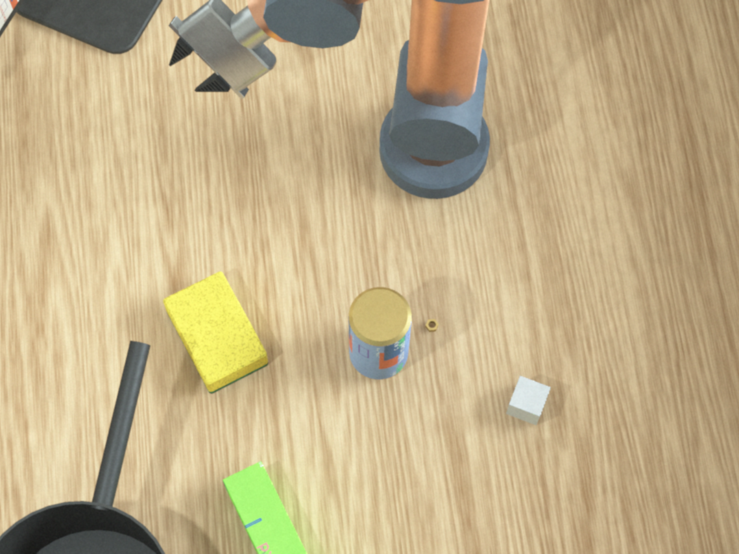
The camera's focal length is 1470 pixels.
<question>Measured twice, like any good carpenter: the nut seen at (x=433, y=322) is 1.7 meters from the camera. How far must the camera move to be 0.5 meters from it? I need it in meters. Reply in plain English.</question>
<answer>That would be 1.2 meters.</answer>
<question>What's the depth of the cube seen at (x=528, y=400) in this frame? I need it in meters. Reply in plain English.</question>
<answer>It's 1.63 meters away.</answer>
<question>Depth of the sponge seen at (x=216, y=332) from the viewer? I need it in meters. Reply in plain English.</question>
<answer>Depth: 1.66 meters.</answer>
